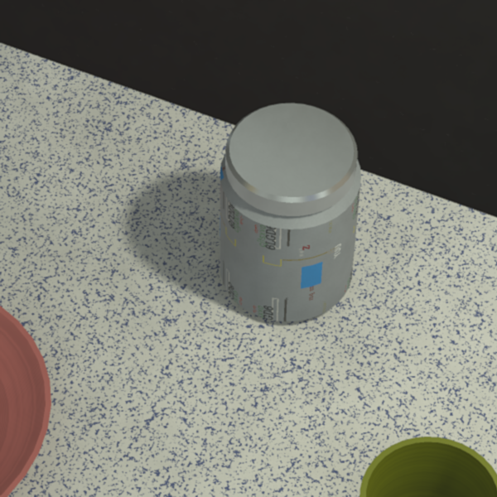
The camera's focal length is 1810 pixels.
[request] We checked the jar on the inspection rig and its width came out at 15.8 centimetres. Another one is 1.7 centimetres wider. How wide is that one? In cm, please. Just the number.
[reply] 17.5
